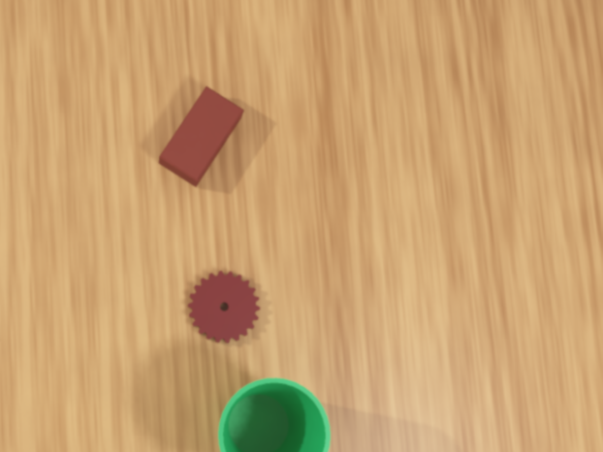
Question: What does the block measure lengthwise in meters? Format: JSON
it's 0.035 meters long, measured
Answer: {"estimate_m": 0.035}

